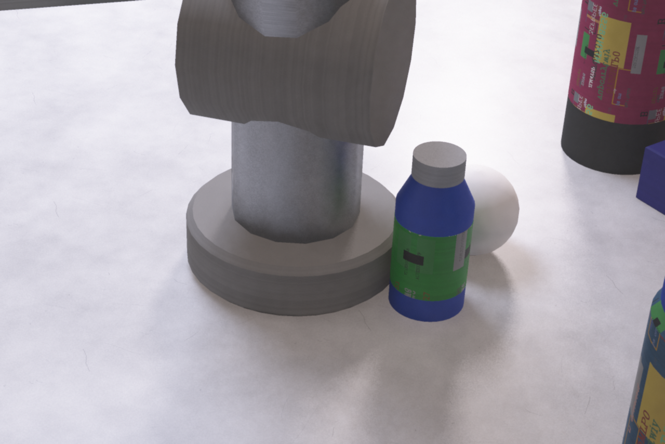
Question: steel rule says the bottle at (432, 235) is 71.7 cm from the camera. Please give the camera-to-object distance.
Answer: 71.7 cm

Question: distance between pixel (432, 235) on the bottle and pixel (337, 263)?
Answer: 5.8 cm

